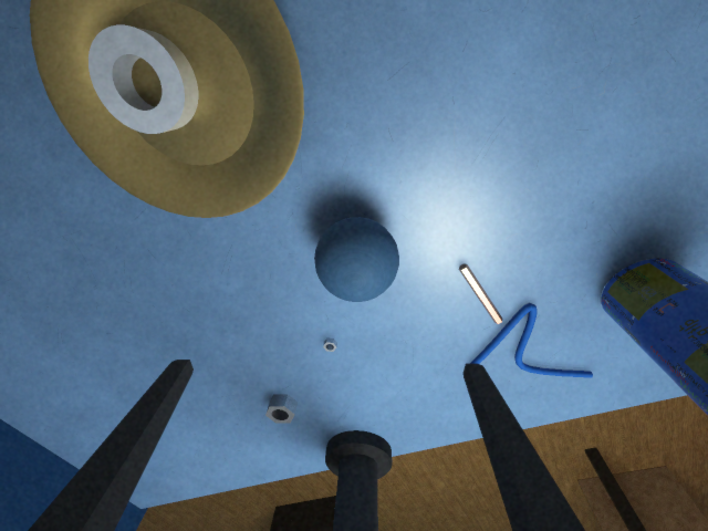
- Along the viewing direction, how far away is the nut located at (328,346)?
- 0.344 m
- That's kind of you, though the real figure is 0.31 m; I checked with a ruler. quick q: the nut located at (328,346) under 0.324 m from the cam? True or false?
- true
